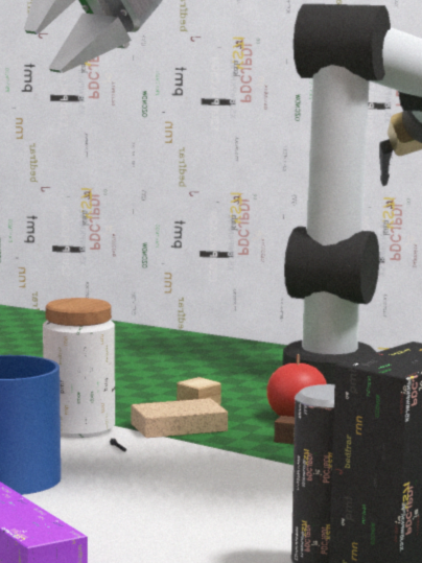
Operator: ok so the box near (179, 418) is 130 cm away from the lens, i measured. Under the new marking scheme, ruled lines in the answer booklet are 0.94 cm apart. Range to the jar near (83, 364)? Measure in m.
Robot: 1.28 m
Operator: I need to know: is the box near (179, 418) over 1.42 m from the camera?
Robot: No
